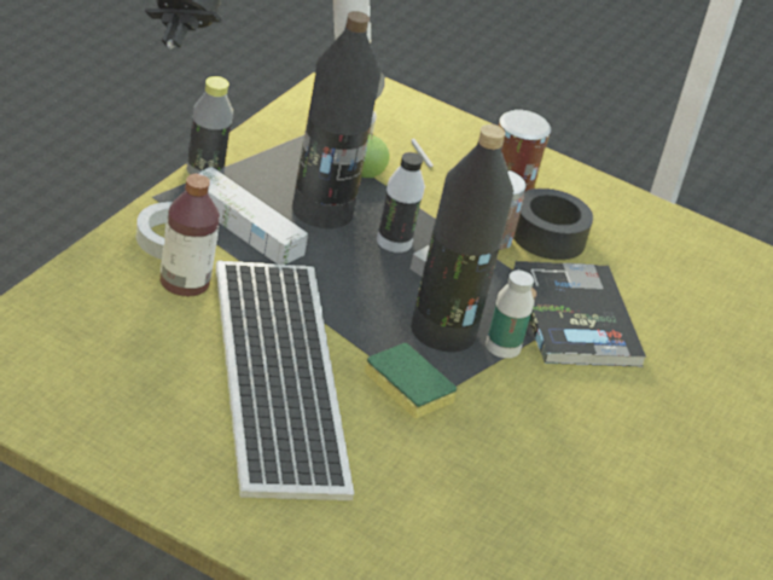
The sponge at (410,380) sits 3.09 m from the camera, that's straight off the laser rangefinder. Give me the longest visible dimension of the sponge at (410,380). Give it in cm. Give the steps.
Distance from the camera ≈ 309.0 cm, as given
Endpoints: (380, 352), (440, 407)
Span in the image = √((440 − 380)² + (407 − 352)²) = 81 px
Focal length ≈ 1800 px
Actual span = distance from the camera × span in the image / focal length = 309.0 × 81 / 1800 = 13.9 cm
